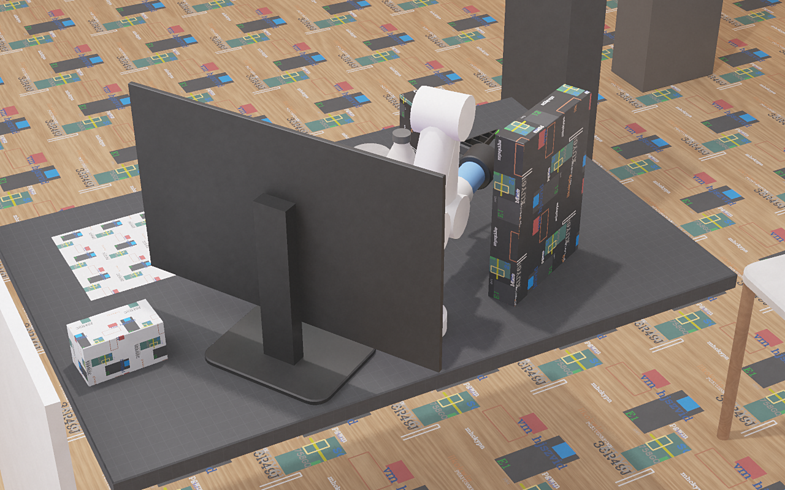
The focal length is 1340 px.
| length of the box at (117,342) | 0.14 m |
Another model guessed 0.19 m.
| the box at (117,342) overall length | 0.14 m |
